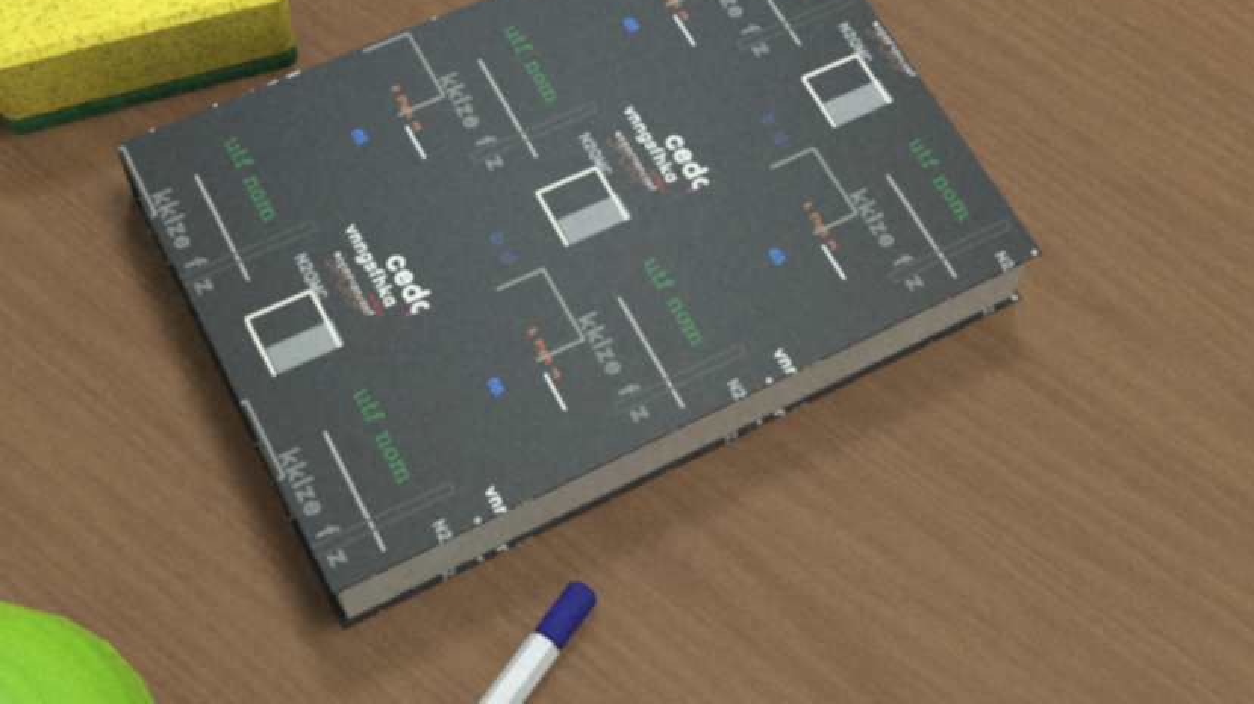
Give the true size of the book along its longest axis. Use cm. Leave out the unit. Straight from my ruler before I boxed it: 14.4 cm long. 14.4
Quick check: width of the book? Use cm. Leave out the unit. 10
